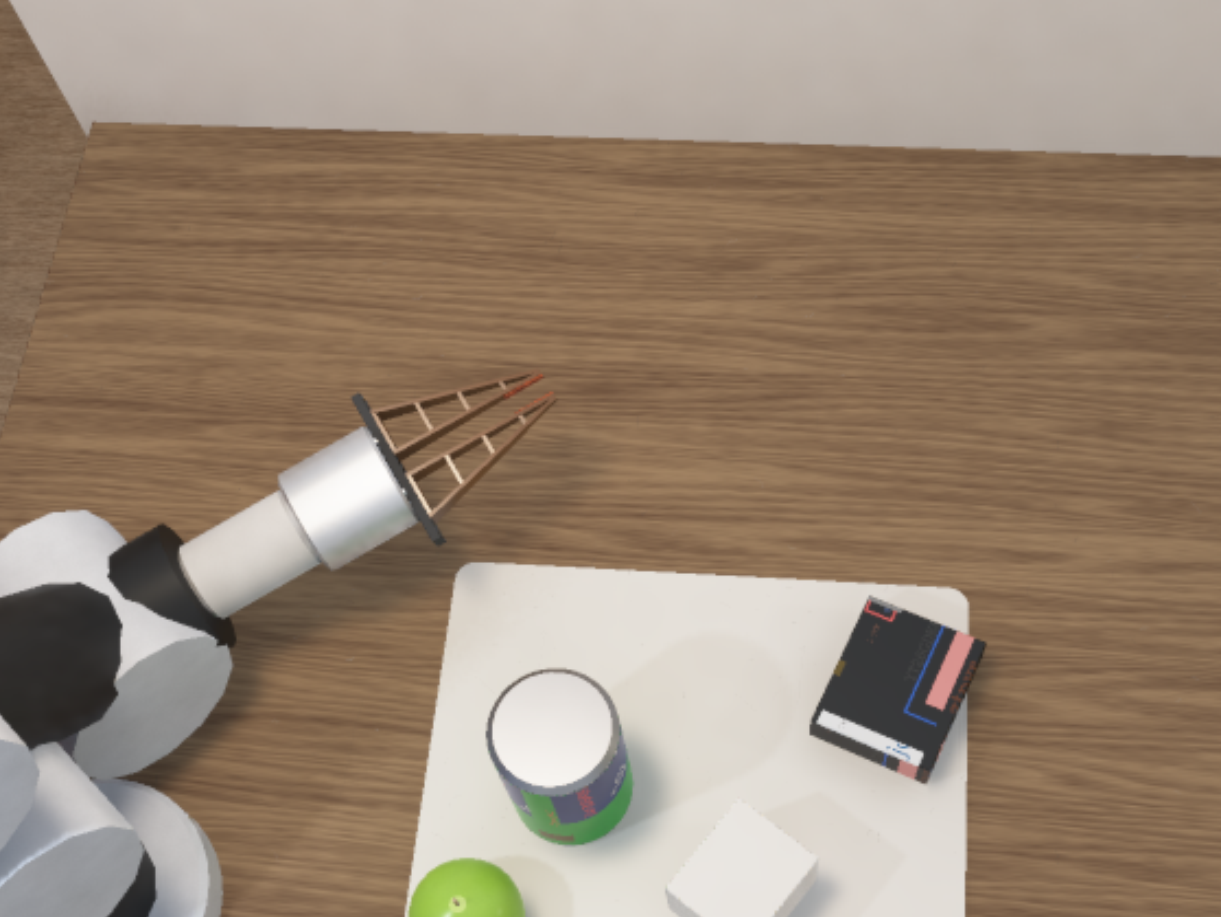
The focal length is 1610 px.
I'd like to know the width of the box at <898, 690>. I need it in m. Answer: 0.074 m
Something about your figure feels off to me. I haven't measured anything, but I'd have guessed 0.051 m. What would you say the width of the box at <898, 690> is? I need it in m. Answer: 0.074 m
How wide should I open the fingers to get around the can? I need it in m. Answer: 0.068 m
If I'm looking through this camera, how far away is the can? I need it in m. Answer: 0.876 m
